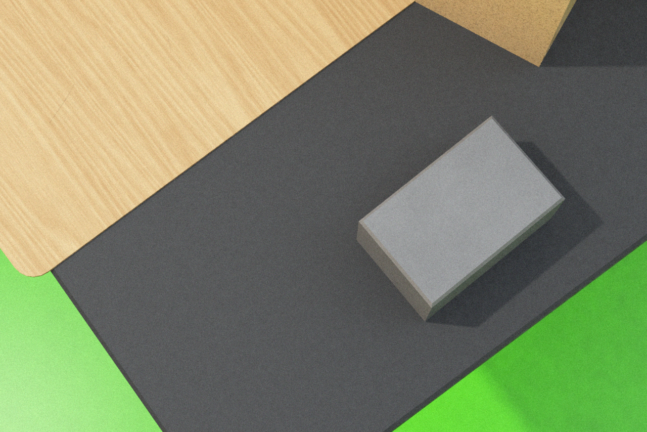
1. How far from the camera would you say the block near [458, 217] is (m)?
0.578
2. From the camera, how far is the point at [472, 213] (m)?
0.578
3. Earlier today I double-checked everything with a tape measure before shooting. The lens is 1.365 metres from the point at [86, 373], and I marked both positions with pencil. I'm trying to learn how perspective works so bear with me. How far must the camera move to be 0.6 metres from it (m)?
0.765
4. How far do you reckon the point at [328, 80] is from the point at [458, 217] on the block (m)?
0.106
